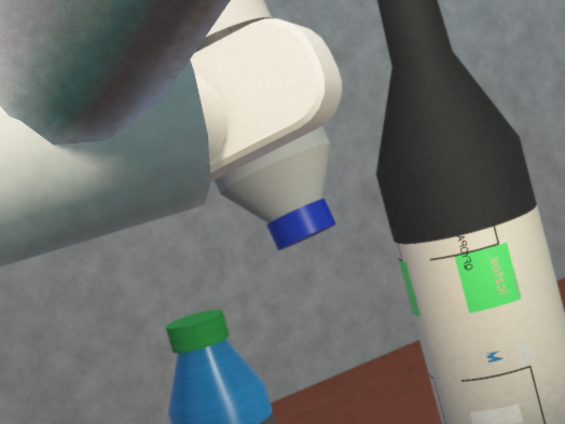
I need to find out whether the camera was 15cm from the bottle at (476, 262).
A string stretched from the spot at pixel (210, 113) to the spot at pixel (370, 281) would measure 322cm.
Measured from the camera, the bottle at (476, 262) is 66cm away.
